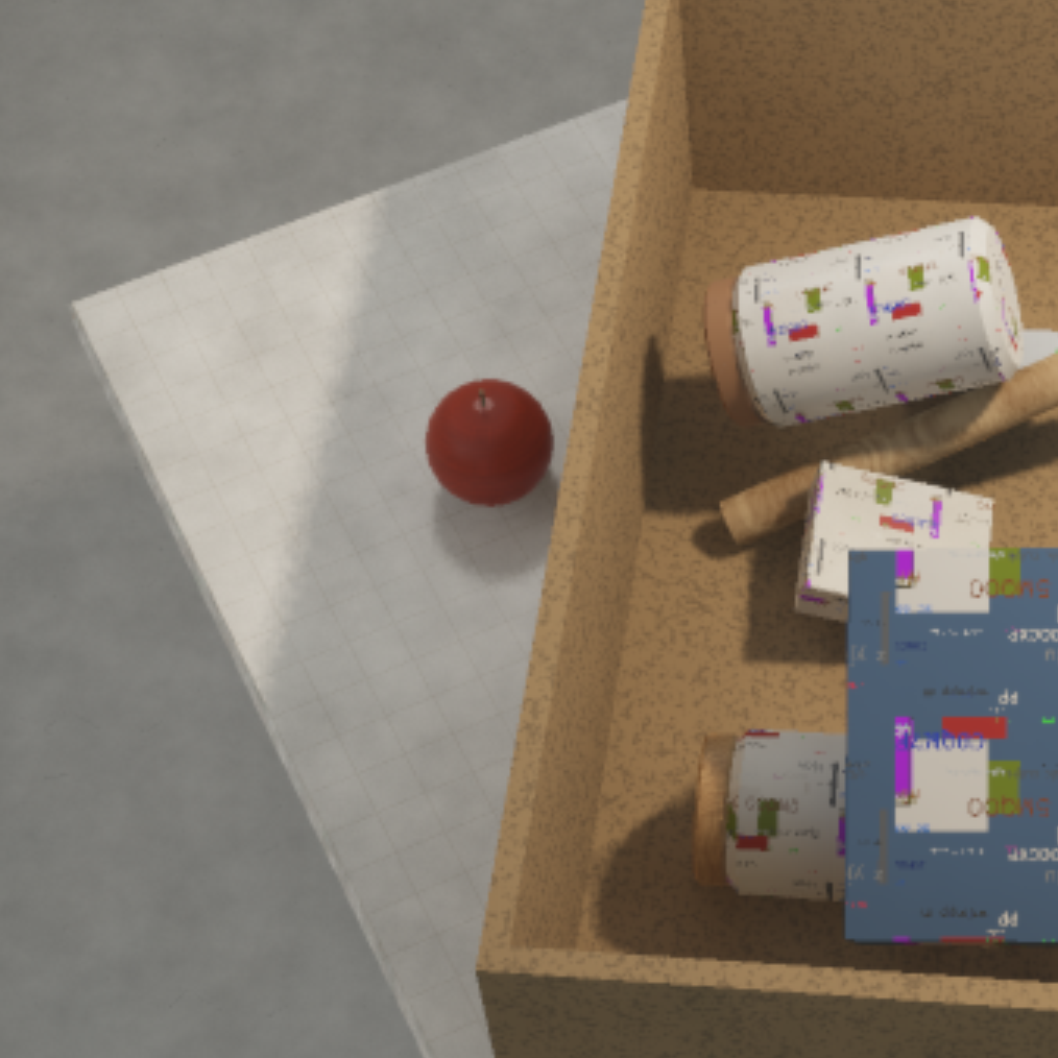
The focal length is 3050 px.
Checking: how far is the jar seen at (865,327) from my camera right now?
Approx. 1.45m.

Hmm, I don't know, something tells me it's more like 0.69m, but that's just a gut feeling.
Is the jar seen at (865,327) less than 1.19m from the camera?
No.

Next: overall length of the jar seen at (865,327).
Approx. 0.15m.

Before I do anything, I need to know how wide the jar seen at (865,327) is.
Approx. 0.08m.

